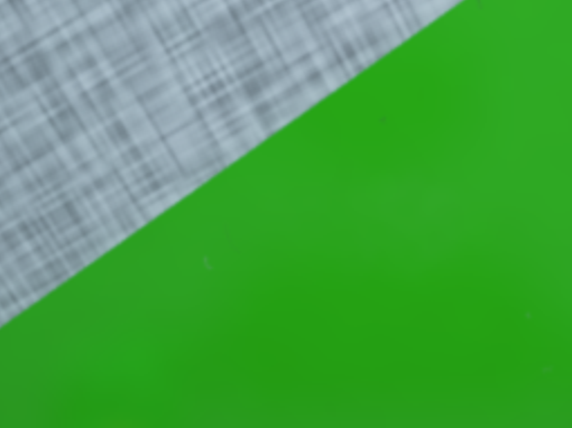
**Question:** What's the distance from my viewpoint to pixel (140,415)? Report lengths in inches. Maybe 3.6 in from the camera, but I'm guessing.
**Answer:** 4.9 in

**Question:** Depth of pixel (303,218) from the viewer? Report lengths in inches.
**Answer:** 4.5 in

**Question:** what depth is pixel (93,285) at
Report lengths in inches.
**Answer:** 4.8 in

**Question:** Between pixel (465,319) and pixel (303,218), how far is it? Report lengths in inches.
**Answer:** 1.3 in

